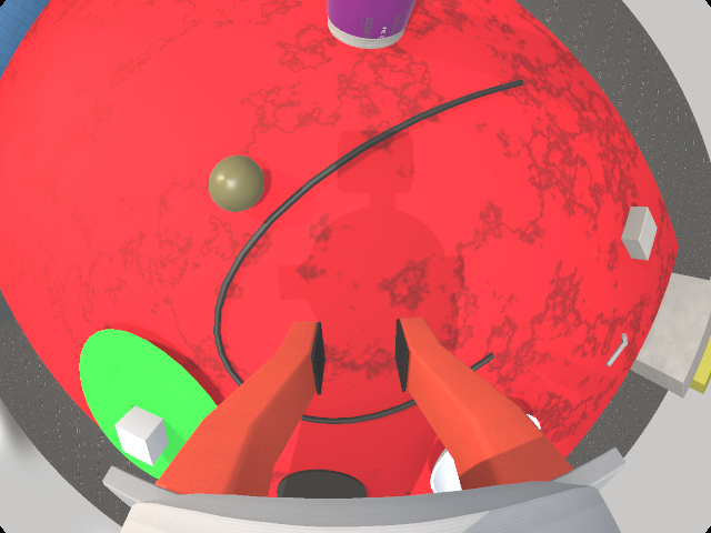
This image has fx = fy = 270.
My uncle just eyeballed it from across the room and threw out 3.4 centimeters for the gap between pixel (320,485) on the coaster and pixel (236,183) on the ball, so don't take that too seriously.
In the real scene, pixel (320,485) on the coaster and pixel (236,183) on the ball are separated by 30 centimeters, point to point.
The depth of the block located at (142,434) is 17.2 centimeters.
